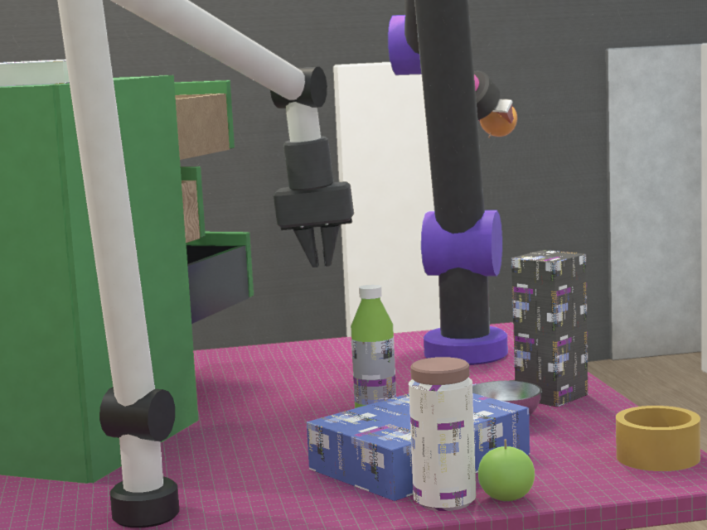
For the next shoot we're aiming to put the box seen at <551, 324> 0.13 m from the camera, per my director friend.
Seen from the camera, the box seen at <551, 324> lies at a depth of 1.68 m.
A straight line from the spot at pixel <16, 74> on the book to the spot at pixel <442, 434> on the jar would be 0.64 m long.
